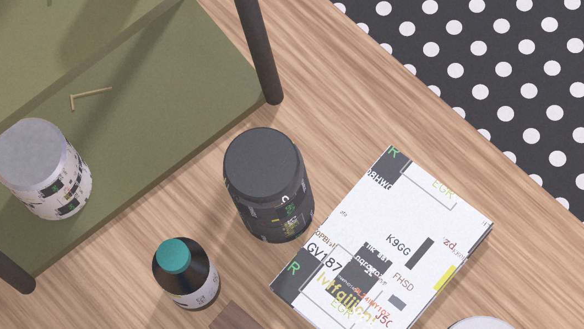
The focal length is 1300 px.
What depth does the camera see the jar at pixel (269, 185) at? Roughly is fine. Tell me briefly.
45 in from the camera.
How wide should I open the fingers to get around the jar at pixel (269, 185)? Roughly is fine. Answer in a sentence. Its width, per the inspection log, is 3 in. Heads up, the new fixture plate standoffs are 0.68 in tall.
No need to estimate: it's 3 in.
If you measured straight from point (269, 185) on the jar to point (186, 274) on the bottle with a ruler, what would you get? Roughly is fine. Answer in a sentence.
I get 5 in.
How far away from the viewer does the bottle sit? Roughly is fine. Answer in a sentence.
It's 50 in away.
